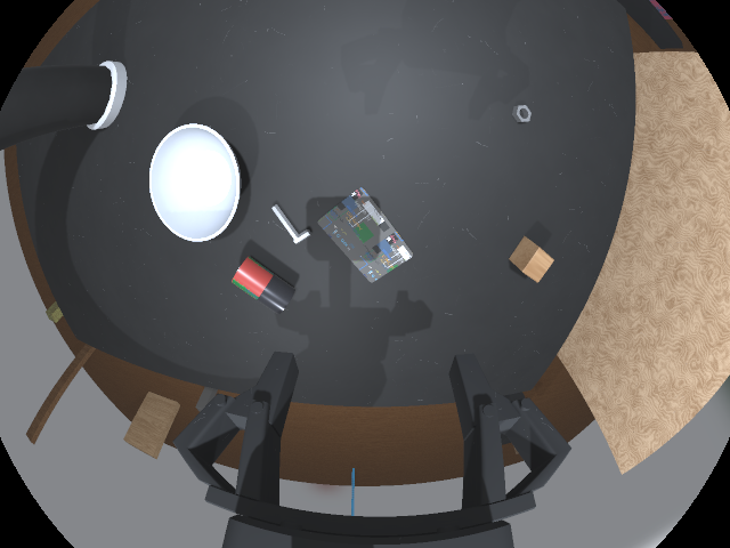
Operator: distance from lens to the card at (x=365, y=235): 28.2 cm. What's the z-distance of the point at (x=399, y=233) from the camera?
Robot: Around 28.2 cm.
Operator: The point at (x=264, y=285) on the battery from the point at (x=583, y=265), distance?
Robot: Around 48.4 cm.
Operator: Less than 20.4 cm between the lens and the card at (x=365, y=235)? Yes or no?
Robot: No.
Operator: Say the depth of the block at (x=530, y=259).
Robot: Around 25.6 cm.
